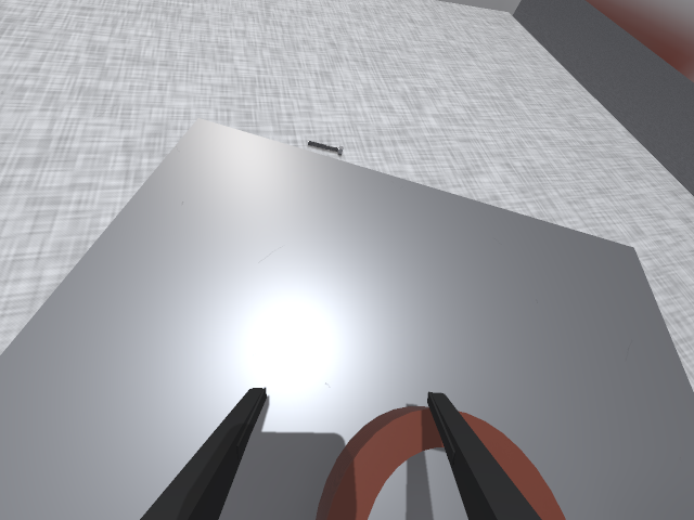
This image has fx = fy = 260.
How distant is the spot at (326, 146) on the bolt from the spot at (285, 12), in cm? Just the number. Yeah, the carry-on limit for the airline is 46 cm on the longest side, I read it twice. 24.5
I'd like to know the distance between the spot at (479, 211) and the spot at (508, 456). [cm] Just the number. 17
